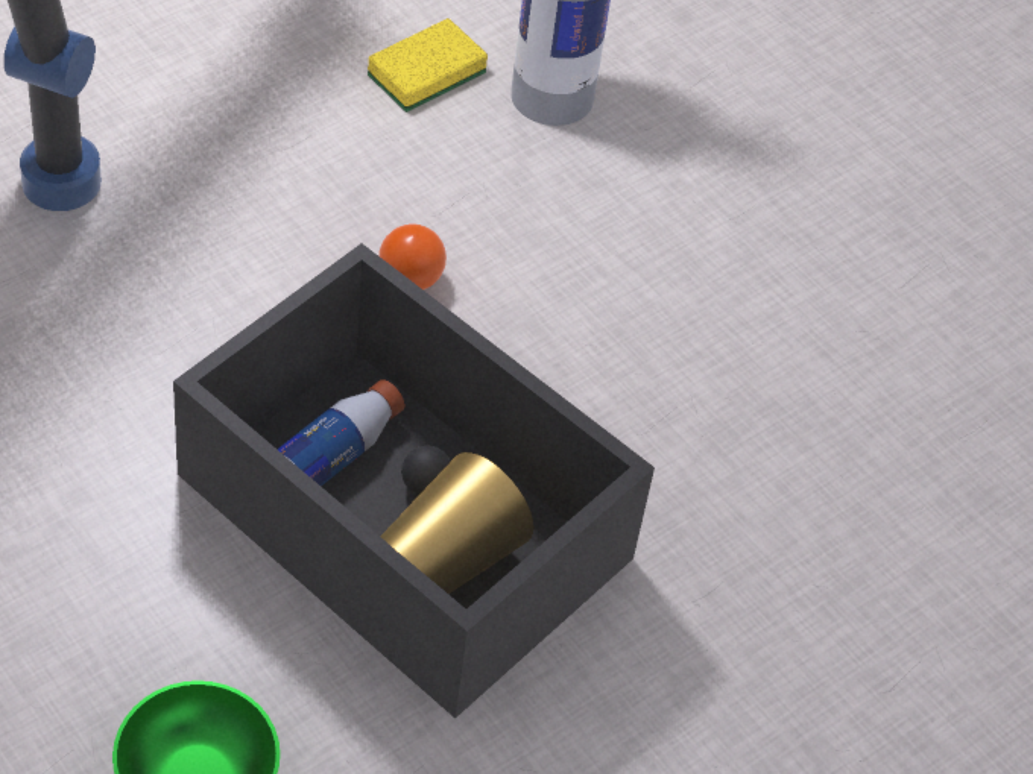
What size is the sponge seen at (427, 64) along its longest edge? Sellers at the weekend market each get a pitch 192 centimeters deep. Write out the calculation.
Distance from the camera ≈ 203.4 cm
Endpoints: (381, 87), (473, 41)
Span in the image = √((473 − 381)² + (87 − 41)²) = 103 px
Focal length ≈ 2240 px
True span = distance from the camera × span in the image ÷ focal length = 203.4 × 103 ÷ 2240 = 9.4 cm
